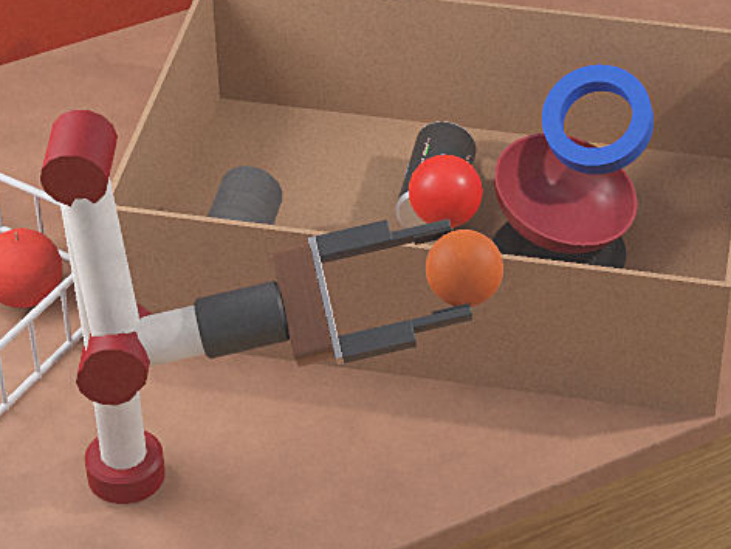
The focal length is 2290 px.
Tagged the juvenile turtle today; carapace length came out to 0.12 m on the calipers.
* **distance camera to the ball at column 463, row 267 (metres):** 1.92
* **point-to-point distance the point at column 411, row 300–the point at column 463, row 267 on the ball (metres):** 0.26
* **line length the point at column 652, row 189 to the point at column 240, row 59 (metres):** 0.48
